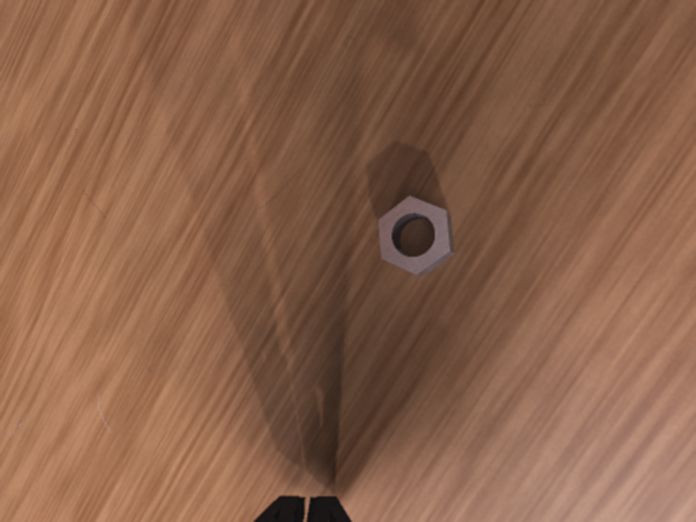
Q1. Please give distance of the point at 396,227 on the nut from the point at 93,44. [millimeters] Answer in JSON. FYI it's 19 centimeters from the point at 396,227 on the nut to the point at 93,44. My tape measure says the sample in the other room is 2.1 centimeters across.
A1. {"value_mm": 190}

